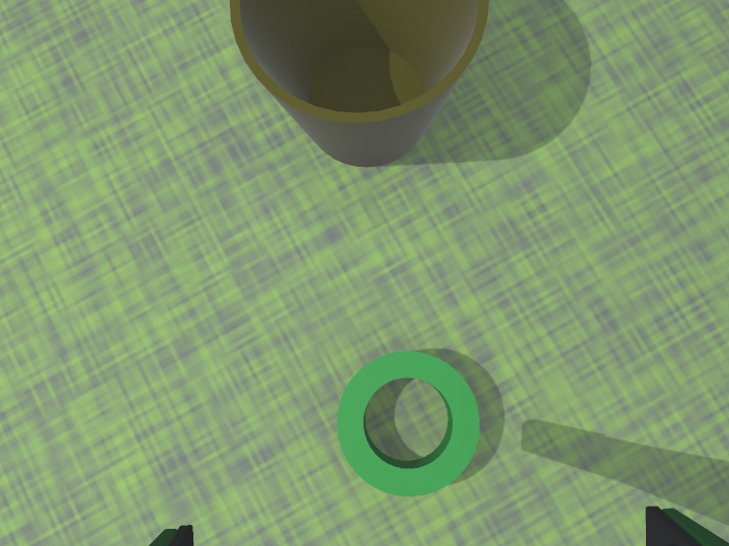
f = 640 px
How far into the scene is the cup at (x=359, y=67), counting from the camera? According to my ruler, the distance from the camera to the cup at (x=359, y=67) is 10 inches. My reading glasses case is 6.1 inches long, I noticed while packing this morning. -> 10 inches
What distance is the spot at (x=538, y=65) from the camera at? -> 10.1 inches
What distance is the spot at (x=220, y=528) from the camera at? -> 9.3 inches
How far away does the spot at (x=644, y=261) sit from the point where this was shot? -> 9.6 inches
